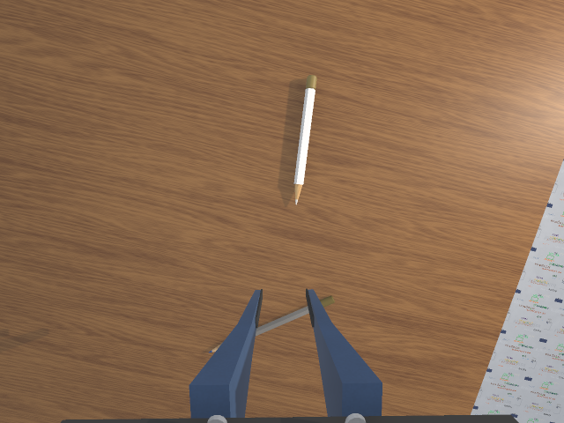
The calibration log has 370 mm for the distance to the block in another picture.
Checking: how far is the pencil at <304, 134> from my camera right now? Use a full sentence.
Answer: The camera depth at the pencil at <304, 134> is 234 mm.
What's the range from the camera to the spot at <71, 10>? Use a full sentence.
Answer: The distance between the lens and the spot at <71, 10> is 228 mm.
